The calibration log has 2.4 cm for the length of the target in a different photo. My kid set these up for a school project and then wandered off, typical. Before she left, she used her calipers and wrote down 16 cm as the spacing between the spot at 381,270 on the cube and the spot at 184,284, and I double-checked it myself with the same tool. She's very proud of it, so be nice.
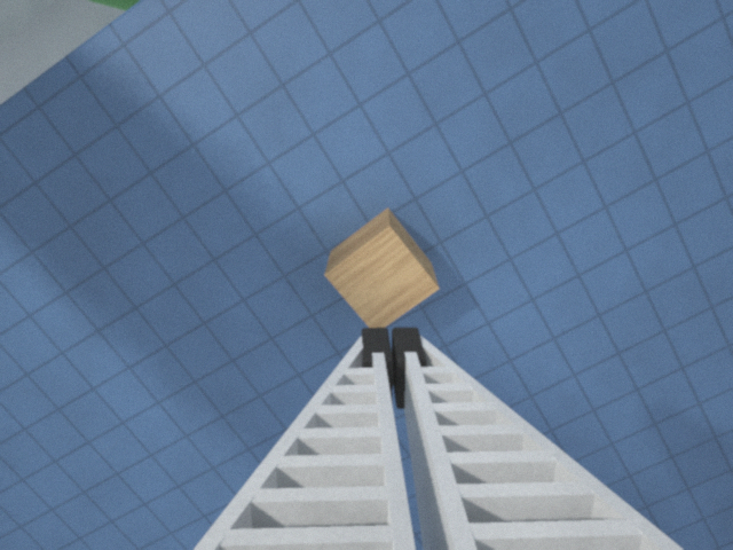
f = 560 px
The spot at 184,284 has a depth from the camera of 42.1 cm.
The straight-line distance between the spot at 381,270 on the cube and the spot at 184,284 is 16 cm.
